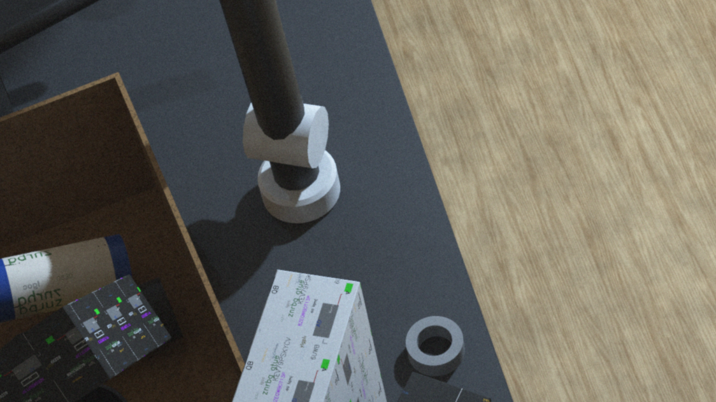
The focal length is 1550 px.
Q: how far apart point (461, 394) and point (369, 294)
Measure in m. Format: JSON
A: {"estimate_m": 0.329}
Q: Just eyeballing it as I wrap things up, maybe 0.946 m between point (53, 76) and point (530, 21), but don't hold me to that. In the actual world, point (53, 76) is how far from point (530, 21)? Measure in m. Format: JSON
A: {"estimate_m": 1.012}
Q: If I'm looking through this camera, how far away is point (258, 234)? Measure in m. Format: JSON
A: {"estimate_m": 1.51}
